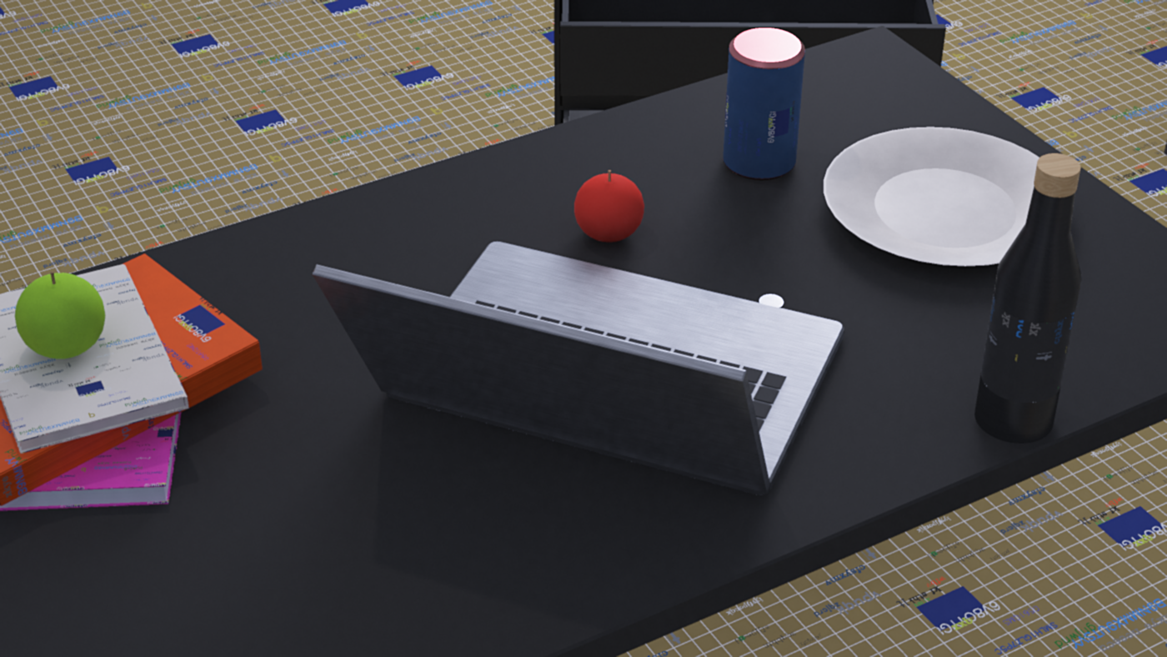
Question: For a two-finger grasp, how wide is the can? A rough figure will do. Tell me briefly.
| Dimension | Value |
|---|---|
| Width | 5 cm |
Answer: It's 5 cm, as stated.

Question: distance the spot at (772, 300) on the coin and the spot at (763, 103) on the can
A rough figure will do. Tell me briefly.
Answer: Straight line: 15 cm.

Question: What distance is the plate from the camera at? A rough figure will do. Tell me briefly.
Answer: 138 cm.

